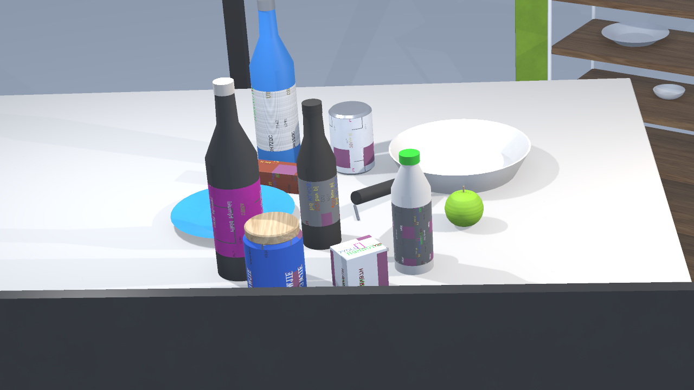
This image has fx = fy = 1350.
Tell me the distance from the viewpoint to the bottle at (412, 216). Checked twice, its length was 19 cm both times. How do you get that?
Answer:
Physical span ~ 19.0 cm (your figure)
Edge pixels: (408, 149), (414, 275)
Span in pixels = sqrt((414 - 408)**2 + (275 - 149)**2) = 126 px
Depth = focal length * physical span / span in pixels = 1350 * 19.0 / 126 = 203.6 cm
